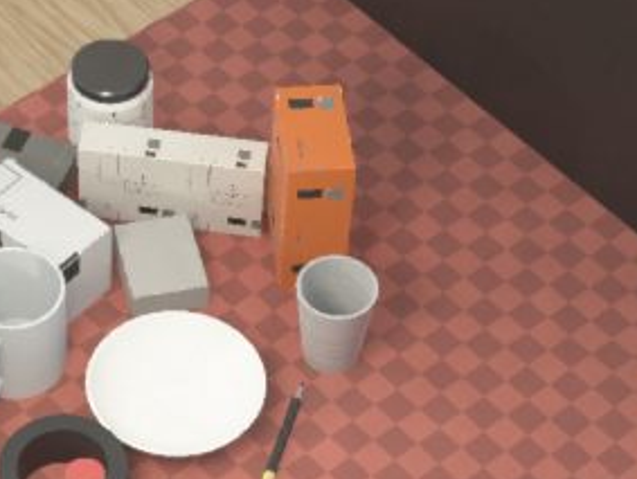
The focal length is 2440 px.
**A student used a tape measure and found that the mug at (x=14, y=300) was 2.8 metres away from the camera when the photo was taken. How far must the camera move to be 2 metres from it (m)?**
0.8 metres.

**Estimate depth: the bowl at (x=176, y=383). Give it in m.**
2.8 metres.

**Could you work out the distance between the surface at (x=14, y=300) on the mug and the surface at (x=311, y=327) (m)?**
0.3 metres.

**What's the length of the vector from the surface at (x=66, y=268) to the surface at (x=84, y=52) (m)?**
0.3 metres.

